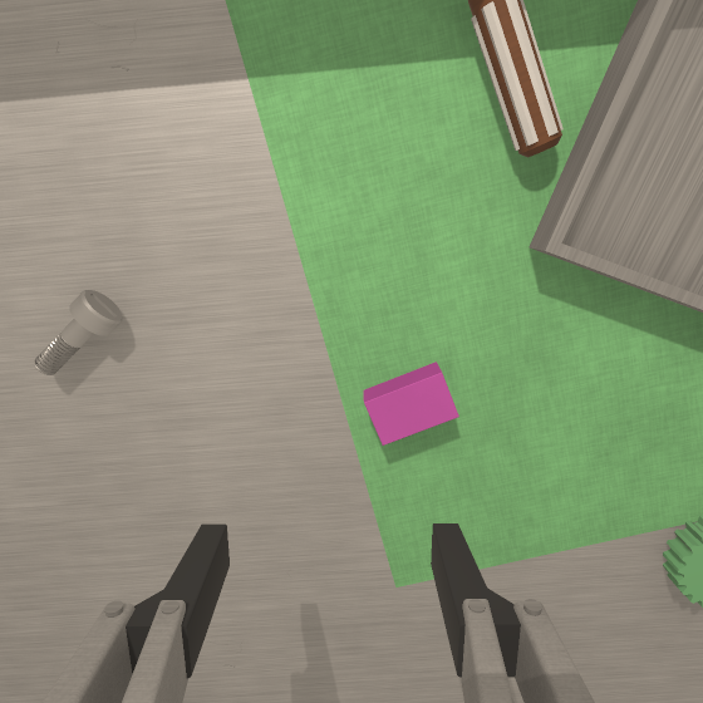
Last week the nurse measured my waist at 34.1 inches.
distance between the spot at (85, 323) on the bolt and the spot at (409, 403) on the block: 6.4 inches
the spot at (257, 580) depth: 12.2 inches
